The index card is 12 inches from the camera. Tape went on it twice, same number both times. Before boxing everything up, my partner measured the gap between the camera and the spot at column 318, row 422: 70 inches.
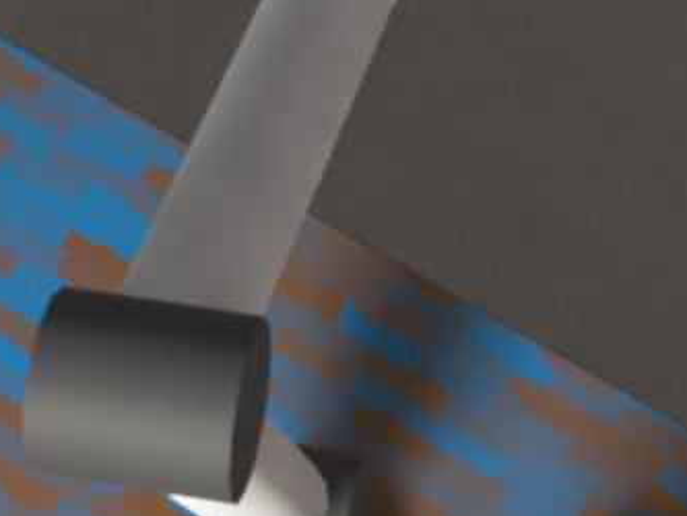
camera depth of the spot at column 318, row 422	70 inches.
